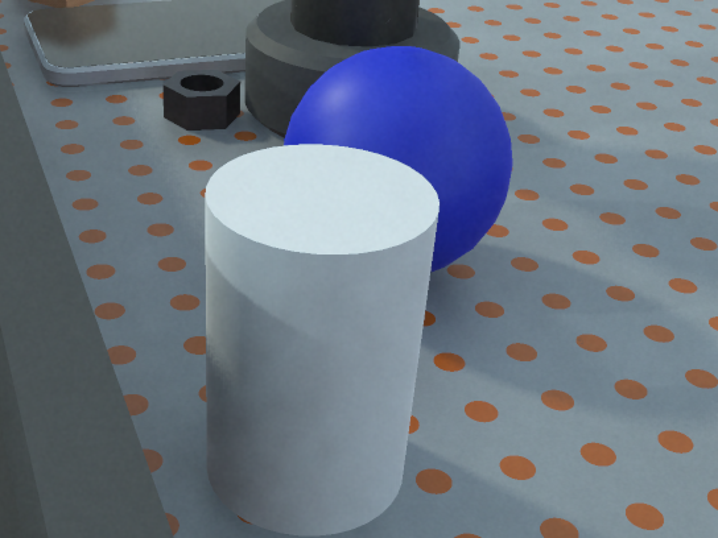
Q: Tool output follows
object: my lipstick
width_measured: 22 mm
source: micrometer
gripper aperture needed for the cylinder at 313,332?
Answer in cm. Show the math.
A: Distance ≈ 21.4 cm
Opposite edges: (206, 339), (420, 339)
Apparent size = 420 - 206 = 214 px
Focal length ≈ 1060 px
Physical size = distance * apparent size / focal length = 21.4 * 214 / 1060 = 4.3 cm
